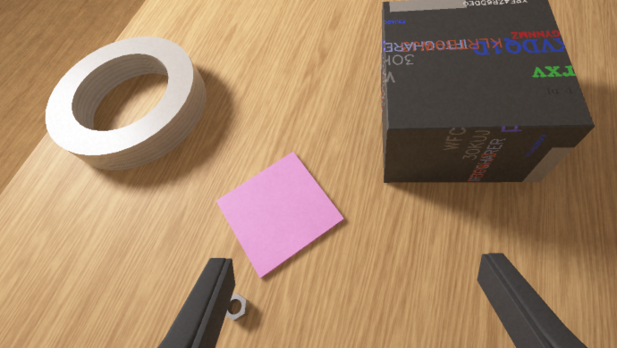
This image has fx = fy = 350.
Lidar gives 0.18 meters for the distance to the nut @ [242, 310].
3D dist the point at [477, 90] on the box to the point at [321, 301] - 0.13 meters
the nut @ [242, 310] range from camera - 0.18 meters
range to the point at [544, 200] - 0.18 meters
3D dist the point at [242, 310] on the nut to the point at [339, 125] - 0.12 meters
